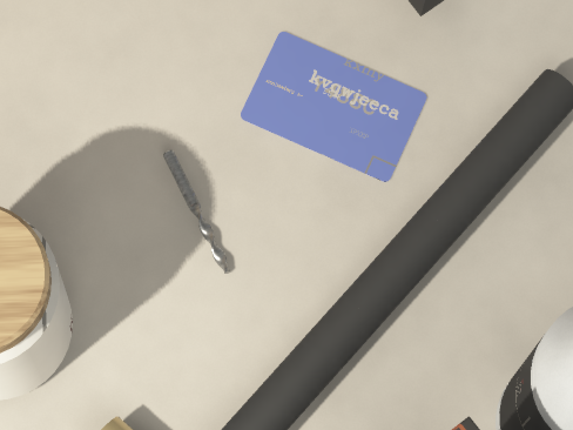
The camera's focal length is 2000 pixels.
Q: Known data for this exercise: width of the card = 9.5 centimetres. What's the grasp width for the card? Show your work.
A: Real span ≈ 9.5 cm (given)
There's nothing to calculate: the width is 9.5 cm.
